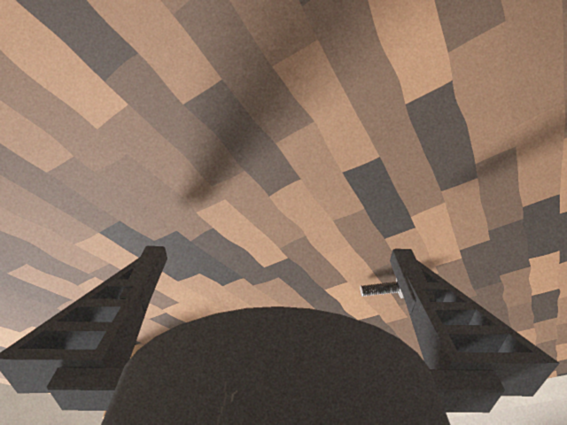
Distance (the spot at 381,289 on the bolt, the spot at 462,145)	3.3 inches
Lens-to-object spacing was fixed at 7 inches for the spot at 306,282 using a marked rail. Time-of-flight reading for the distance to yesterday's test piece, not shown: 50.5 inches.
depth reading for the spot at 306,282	7 inches
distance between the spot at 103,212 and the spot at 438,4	5 inches
